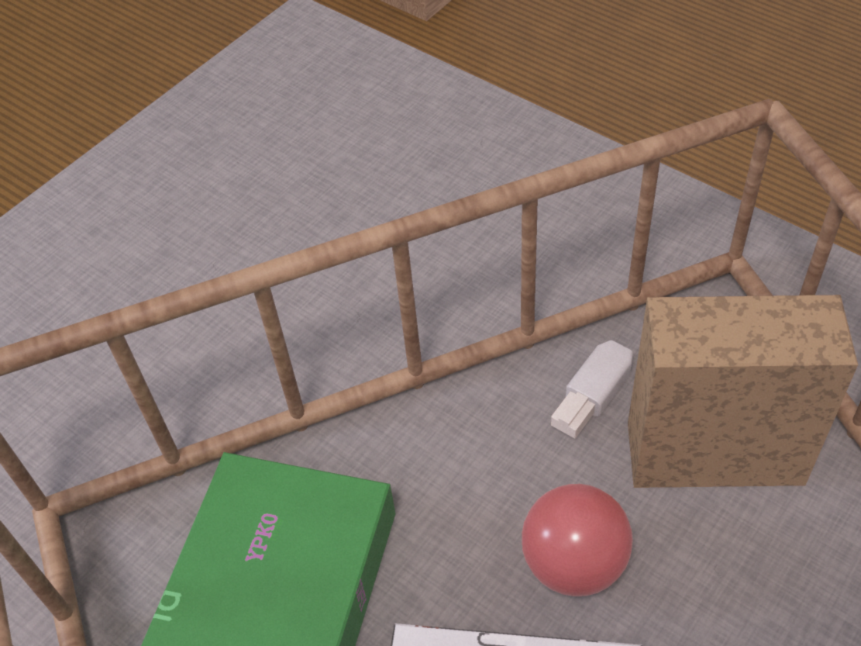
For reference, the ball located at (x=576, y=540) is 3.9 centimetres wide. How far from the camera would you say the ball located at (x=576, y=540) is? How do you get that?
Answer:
Real size ≈ 3.9 cm (as stated)
Opposite edges: (521, 540), (632, 540)
Apparent size = 632 - 521 = 111 px
Focal length ≈ 1100 px
Distance = focal length · real size / apparent size = 1100 · 3.9 / 111 = 38.6 cm
